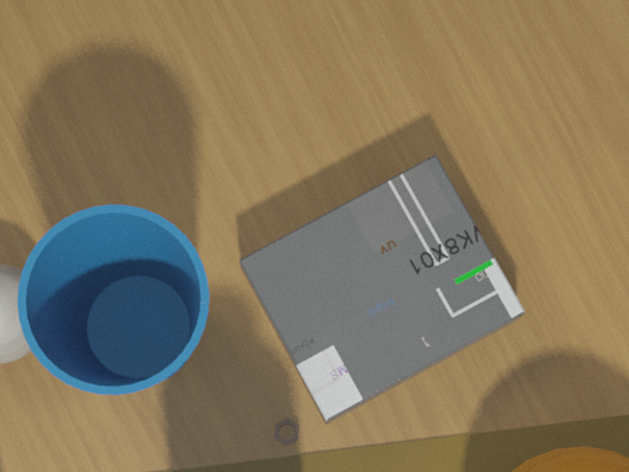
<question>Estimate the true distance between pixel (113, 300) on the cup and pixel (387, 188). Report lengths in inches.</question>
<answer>The straight-line distance between pixel (113, 300) on the cup and pixel (387, 188) is 4.8 inches.</answer>
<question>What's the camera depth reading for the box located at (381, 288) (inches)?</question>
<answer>The box located at (381, 288) is at a depth of 27.7 inches.</answer>
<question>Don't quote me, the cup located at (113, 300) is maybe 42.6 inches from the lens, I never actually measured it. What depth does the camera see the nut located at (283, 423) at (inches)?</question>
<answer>In camera coordinates, the nut located at (283, 423) has a depth of 28.3 inches.</answer>
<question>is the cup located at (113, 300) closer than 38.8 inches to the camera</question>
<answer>yes</answer>
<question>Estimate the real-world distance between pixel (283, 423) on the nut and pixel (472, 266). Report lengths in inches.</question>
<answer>Going straight from pixel (283, 423) on the nut to pixel (472, 266) covers 3.9 inches.</answer>
